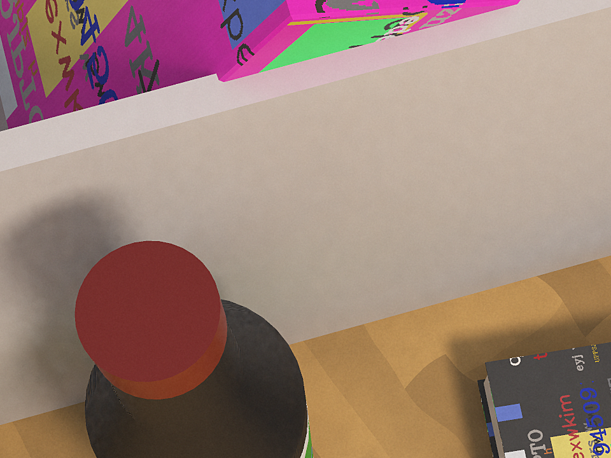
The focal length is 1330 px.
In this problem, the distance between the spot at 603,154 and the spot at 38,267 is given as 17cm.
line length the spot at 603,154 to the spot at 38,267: 17cm
